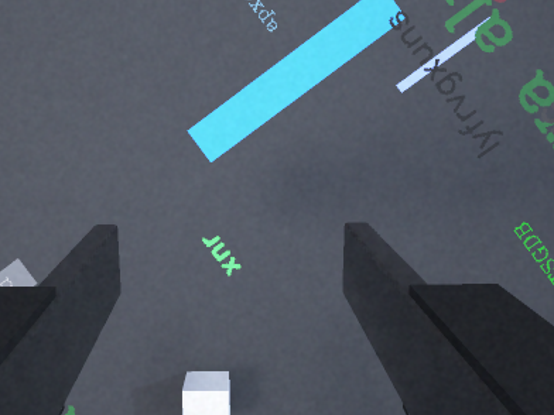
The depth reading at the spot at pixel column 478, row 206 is 246 millimeters.
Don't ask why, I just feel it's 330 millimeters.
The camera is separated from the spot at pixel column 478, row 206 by 246 millimeters.
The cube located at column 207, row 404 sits 228 millimeters from the camera.
